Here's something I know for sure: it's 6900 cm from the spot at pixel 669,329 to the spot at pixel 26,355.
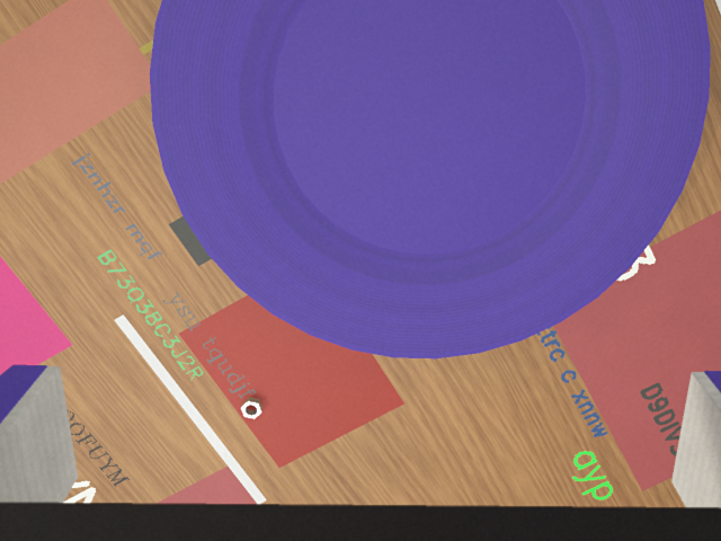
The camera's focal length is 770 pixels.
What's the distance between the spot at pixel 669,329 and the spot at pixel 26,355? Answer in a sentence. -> That 6900 cm doesn't fit this picture. I'd estimate 34.5 cm.
